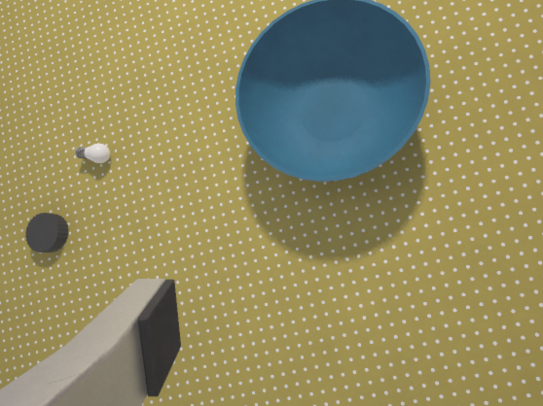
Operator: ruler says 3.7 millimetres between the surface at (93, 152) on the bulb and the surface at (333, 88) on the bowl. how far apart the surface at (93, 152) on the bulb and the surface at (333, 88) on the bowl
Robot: About 245 millimetres, going by the photo. Is 3.7 millimetres a typo?
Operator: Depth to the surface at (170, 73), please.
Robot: ~387 millimetres
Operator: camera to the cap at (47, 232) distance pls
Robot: ~383 millimetres
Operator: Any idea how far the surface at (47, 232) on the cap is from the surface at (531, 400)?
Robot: ~456 millimetres
